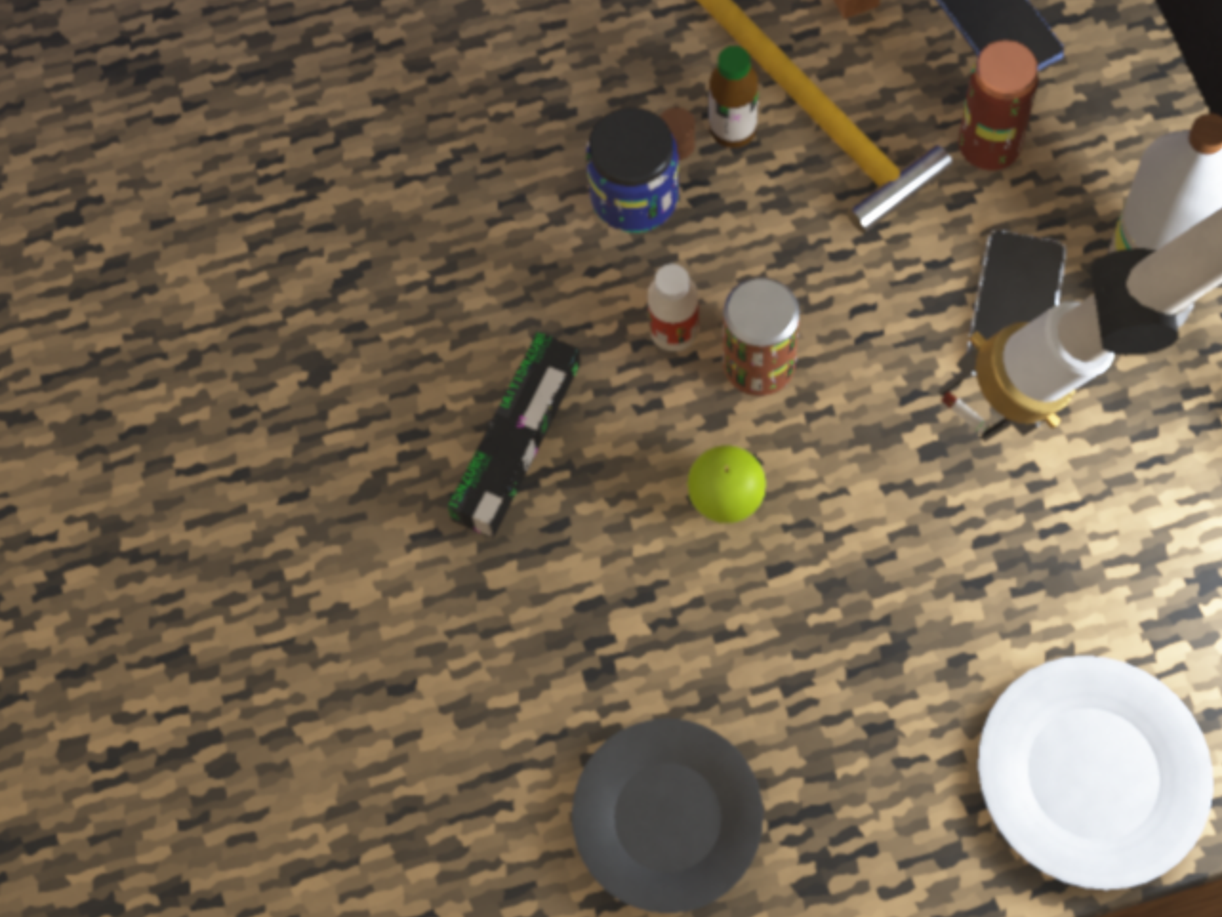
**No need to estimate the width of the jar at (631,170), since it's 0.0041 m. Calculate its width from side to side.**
0.0041 m can't be right. It looks like about 0.08 m.

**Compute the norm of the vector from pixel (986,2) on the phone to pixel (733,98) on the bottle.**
About 0.31 m.

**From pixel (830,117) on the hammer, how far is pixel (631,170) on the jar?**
About 0.23 m.

